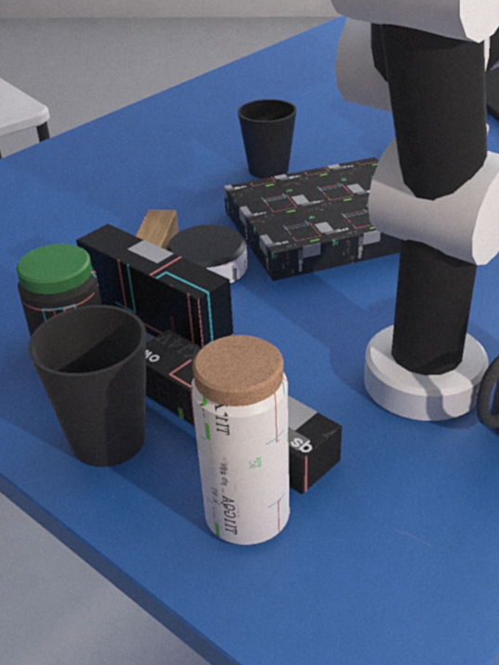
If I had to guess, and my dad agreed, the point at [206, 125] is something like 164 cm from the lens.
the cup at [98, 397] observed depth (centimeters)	60.4
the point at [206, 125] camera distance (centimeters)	120.9
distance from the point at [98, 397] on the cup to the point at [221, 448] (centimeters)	12.2
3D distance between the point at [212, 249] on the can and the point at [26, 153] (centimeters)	43.7
